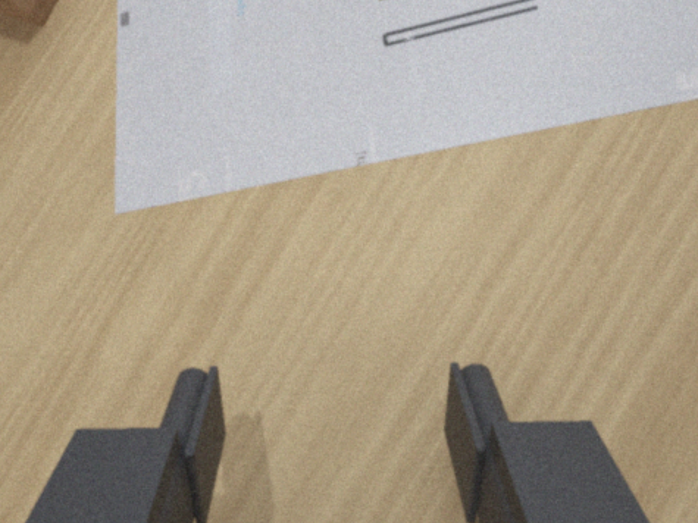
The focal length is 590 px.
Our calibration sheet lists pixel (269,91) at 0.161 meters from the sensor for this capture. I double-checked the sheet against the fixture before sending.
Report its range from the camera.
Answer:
0.161 meters, going by the figure you gave.
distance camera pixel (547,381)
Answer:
0.126 meters from the camera.
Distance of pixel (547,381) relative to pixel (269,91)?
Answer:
I get 0.103 meters.
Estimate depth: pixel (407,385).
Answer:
0.134 meters.
